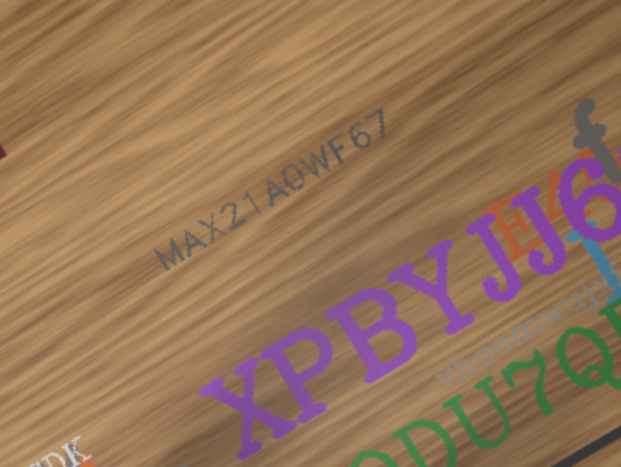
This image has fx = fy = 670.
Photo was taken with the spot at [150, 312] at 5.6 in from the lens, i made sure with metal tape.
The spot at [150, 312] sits 5.6 in from the camera.
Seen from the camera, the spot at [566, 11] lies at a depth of 5.5 in.
